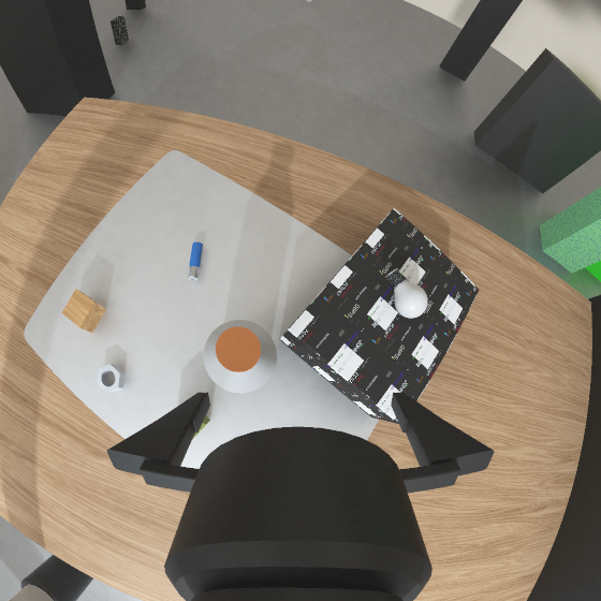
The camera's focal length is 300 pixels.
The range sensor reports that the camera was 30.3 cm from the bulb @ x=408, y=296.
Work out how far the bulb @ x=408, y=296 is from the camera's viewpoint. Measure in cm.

30.3 cm.

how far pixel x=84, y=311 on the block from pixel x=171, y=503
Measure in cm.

26.7 cm.

